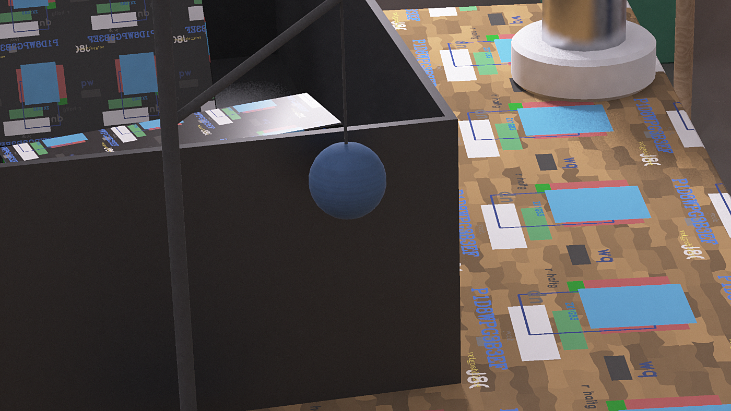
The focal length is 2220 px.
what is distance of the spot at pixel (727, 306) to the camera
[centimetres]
approximately 140.9 cm
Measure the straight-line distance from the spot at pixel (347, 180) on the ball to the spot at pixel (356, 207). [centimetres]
approximately 1.7 cm
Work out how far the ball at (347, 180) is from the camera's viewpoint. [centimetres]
approximately 119.8 cm
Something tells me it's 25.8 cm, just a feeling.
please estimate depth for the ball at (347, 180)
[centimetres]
approximately 119.8 cm
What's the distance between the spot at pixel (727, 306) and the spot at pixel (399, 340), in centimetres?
approximately 23.5 cm
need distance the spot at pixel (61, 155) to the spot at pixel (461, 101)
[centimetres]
approximately 53.1 cm
